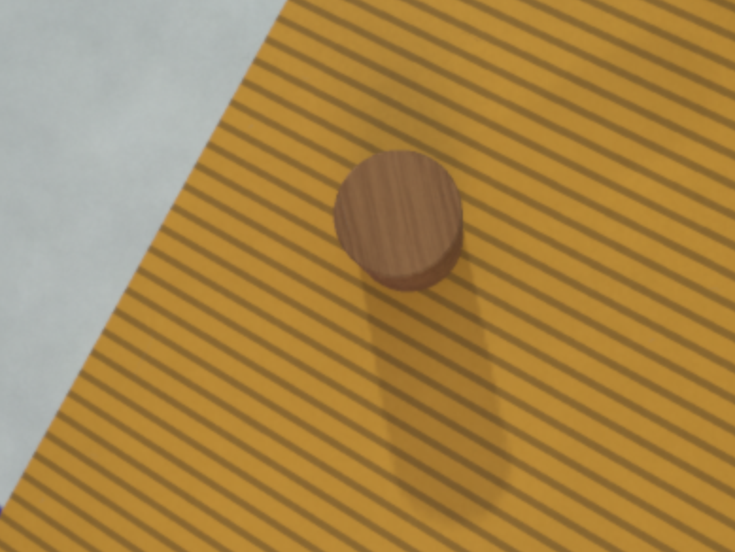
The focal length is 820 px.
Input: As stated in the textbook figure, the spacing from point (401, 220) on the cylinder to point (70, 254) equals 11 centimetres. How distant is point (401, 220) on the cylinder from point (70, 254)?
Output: 11 centimetres
